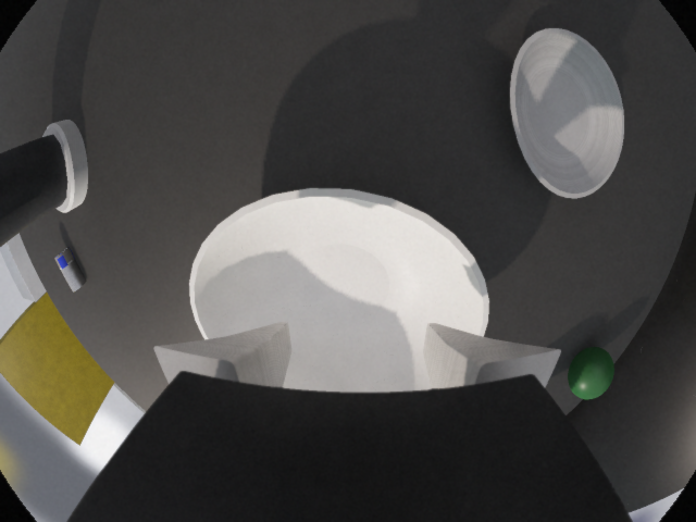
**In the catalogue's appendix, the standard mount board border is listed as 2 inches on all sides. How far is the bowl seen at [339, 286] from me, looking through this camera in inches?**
around 6.5 inches

